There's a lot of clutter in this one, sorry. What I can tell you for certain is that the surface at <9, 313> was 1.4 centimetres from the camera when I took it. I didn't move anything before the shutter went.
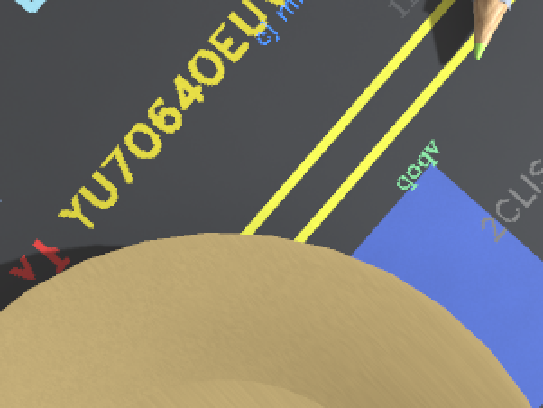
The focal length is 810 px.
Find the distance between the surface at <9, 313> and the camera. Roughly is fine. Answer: 1.4 centimetres can't be right. It looks like about 20 centimetres.
